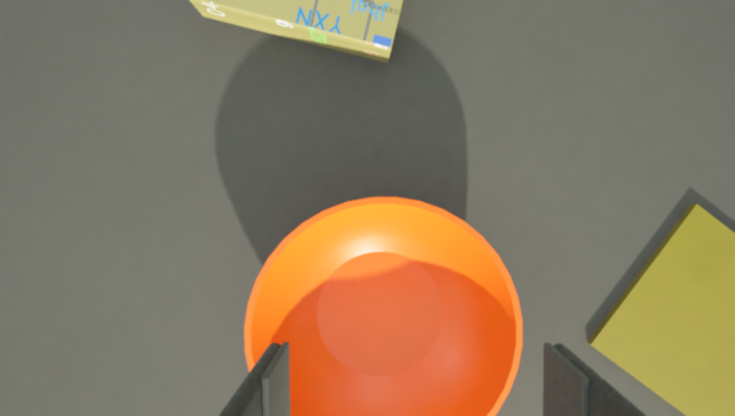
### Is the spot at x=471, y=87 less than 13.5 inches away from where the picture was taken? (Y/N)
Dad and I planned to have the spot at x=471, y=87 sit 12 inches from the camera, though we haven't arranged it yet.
Y

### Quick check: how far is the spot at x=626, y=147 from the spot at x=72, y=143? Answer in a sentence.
In the real scene, the spot at x=626, y=147 and the spot at x=72, y=143 are separated by 12 inches, point to point.

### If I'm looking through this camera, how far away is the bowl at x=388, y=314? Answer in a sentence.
Along the camera's viewing axis, the bowl at x=388, y=314 is 9.3 inches out.

